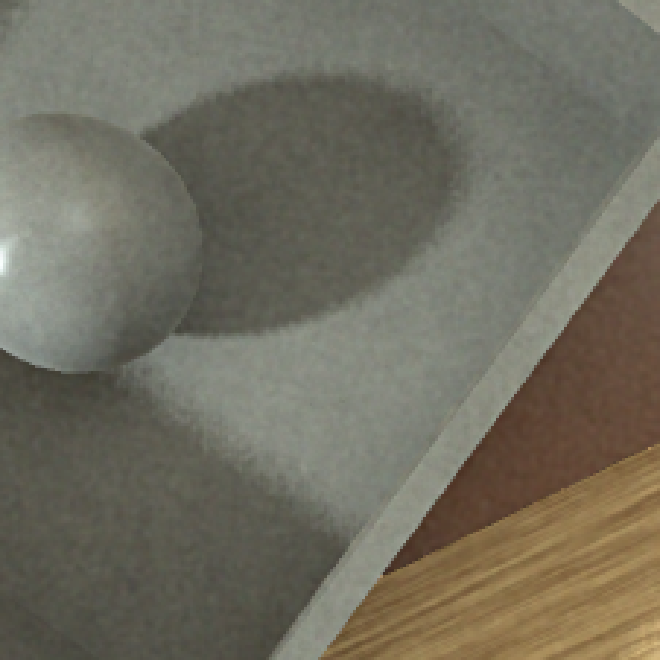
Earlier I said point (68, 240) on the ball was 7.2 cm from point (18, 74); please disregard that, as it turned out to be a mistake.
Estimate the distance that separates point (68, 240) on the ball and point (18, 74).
The distance is about 8.6 cm.
